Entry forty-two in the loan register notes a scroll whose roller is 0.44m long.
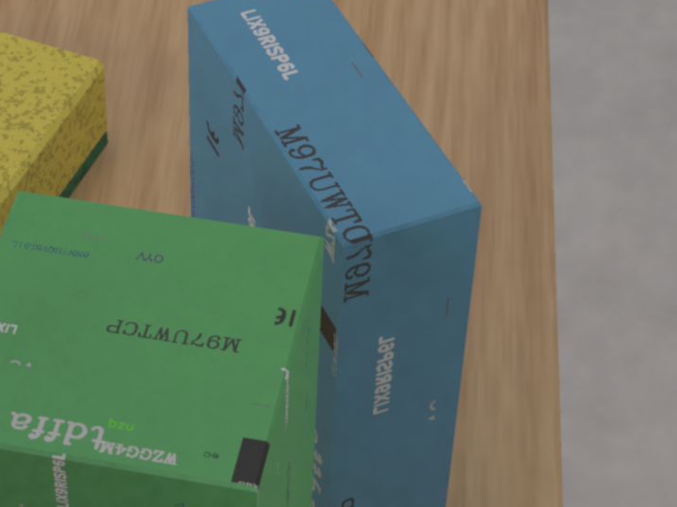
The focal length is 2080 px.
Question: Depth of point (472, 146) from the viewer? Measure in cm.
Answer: Around 75.4 centimetres.

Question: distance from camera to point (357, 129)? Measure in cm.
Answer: Depth: 52.3 centimetres.

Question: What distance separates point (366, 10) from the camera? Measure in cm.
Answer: Roughly 80.7 centimetres from the viewpoint.

